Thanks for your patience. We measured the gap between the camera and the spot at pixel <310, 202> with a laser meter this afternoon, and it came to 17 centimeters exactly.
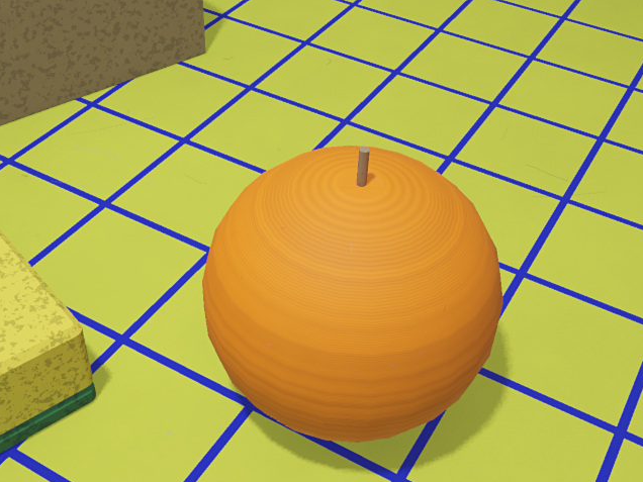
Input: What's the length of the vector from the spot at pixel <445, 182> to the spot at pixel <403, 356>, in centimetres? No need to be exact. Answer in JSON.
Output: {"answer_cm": 4}
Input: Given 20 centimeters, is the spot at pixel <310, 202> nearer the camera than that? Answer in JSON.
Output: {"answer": true}
